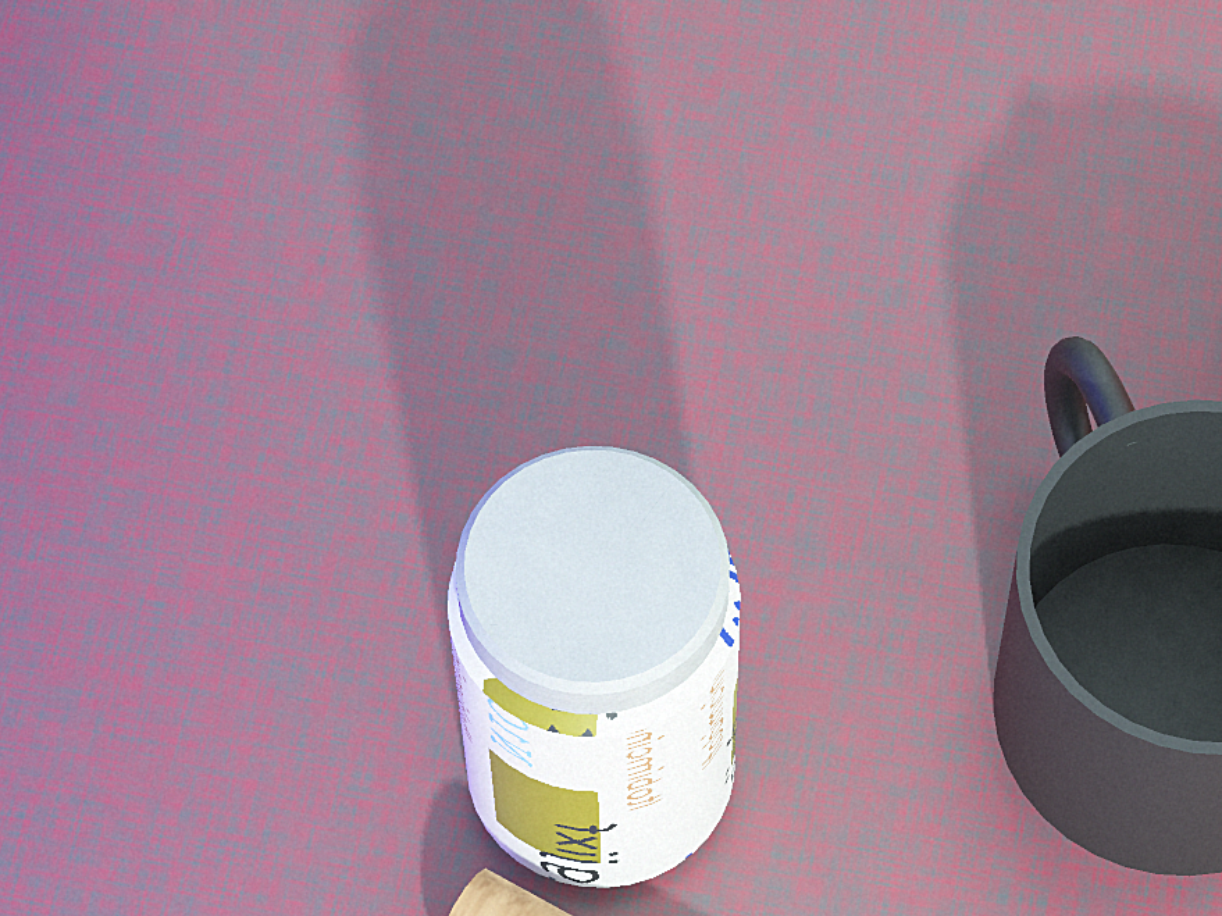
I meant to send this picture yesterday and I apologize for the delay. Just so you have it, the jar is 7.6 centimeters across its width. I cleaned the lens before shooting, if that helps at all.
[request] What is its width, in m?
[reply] 0.076 metres
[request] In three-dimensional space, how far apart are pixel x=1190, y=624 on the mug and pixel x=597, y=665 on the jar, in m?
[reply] 0.237 metres
